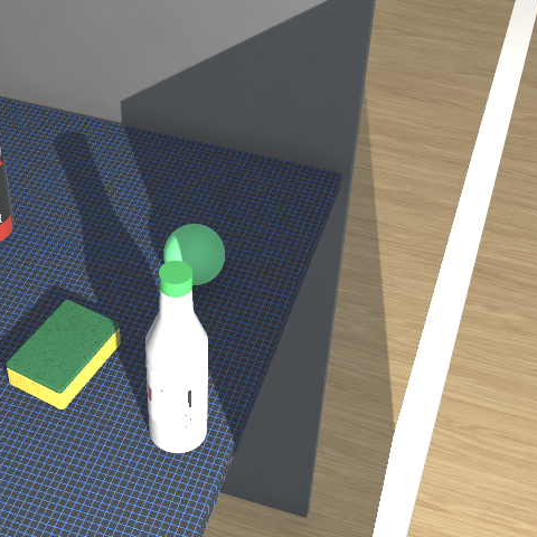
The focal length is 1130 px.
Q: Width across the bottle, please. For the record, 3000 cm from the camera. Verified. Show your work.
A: 3000 cm can't be right, so I'll go by the picture.
Depth ≈ 106.8 cm
Opposite edges: (145, 356), (207, 356)
Span in pixels = 207 − 145 = 62 px
Physical span = depth × span in pixels ÷ focal length = 106.8 × 62 ÷ 1130 = 5.9 cm
